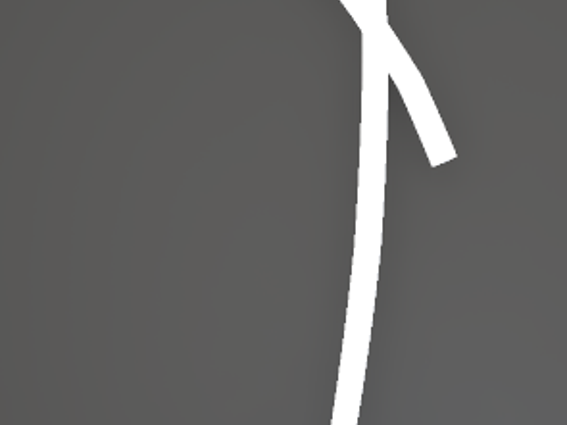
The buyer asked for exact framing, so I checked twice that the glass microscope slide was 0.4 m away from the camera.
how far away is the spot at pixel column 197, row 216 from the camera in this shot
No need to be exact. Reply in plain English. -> Roughly 0.12 m.
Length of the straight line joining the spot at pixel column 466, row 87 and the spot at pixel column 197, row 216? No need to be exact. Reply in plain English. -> About 0.06 m apart.
